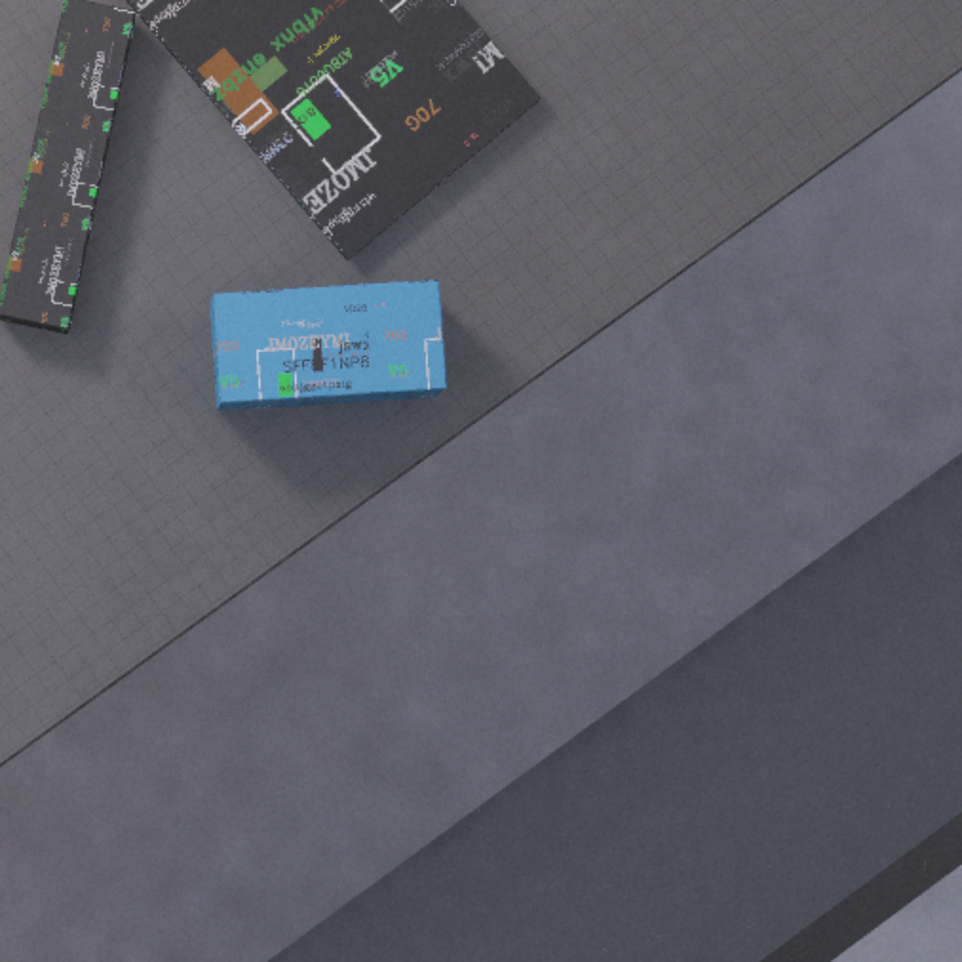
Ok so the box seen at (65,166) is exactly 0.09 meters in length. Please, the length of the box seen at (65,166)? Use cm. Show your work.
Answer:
True size = 9.0 cm (as stated)
So the length is 9.0 cm.
